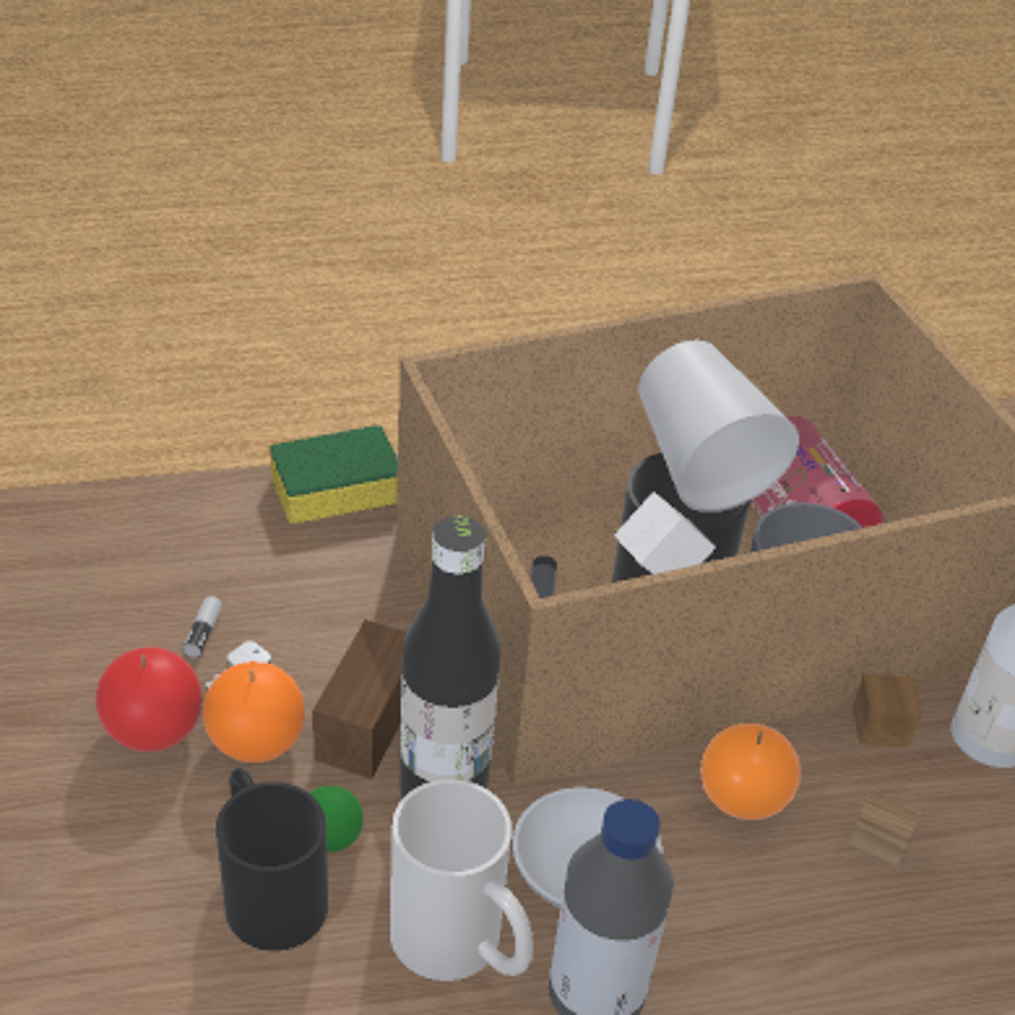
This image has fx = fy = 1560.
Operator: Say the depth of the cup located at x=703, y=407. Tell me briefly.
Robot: Somewhere near 1043 mm.
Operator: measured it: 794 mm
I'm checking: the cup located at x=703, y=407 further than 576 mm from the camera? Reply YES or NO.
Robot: YES
